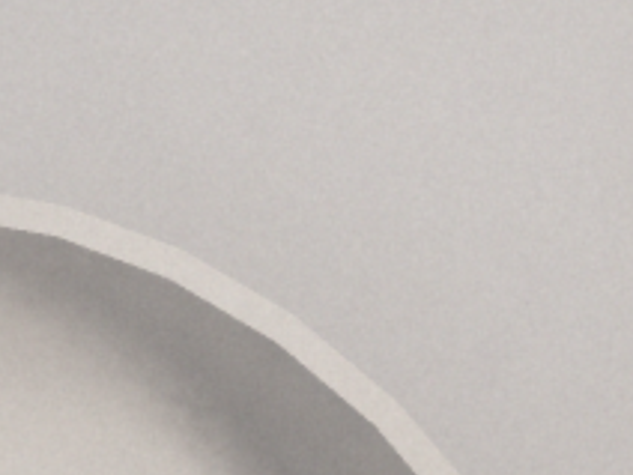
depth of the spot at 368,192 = 15 cm.
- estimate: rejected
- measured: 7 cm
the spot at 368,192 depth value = 7 cm.
